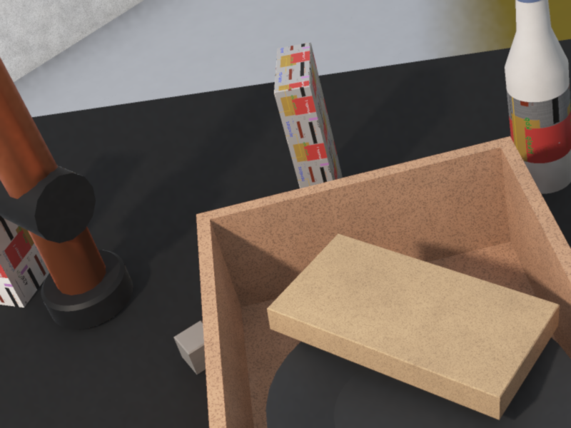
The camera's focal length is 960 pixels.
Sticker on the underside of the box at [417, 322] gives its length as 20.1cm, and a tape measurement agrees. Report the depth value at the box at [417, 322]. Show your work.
Real span: about 20.1 cm (your figure)
Endpoints: (302, 272), (533, 363)
Apparent span = sqrt((533 - 302)^2 + (363 - 272)^2) = 248 px
Depth = focal length * real span / apparent span = 960 * 20.1 / 248 = 77.8 cm
